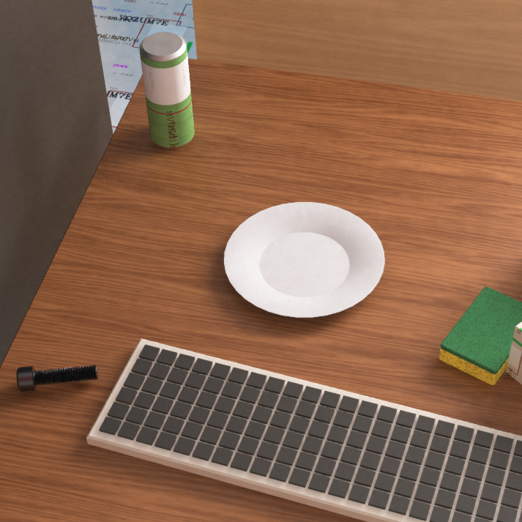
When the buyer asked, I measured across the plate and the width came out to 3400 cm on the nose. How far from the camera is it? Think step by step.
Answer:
3400 cm can't be right, so I'll go by the picture.
True size ~ 17.2 cm
Endpoints: (224, 259), (383, 259)
Apparent size = 383 - 224 = 159 px
Focal length ~ 1170 px
Depth = focal length * true size / apparent size = 1170 * 17.2 / 159 = 126.6 cm
